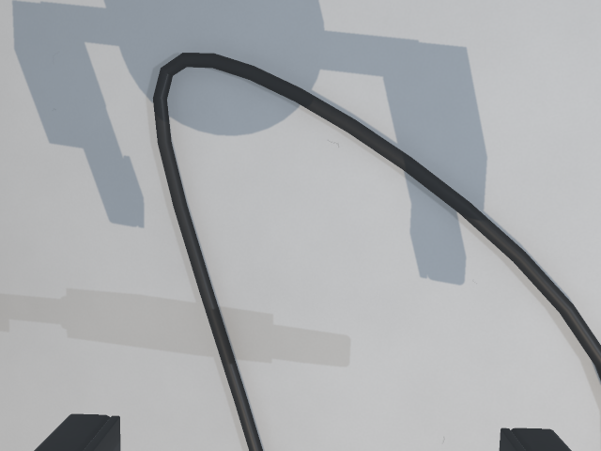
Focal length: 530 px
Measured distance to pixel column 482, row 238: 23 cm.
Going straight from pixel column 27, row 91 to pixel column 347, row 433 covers 23 cm.
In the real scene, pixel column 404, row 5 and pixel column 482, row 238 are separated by 11 cm, point to point.
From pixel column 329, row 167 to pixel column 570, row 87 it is 10 cm.
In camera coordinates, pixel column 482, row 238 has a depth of 23 cm.
